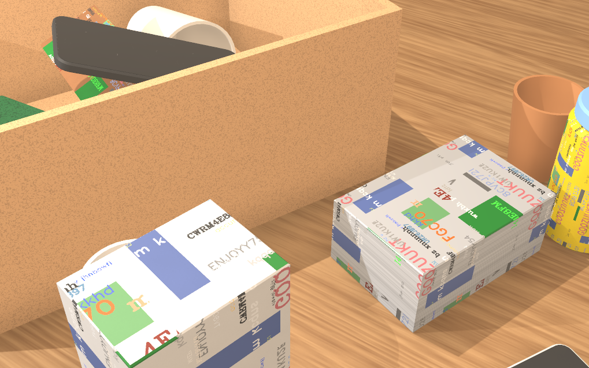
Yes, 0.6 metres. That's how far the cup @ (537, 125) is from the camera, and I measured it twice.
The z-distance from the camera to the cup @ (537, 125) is 0.6 metres.
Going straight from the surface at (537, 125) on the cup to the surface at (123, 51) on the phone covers 0.34 metres.
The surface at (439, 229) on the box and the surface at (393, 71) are 0.14 metres apart.
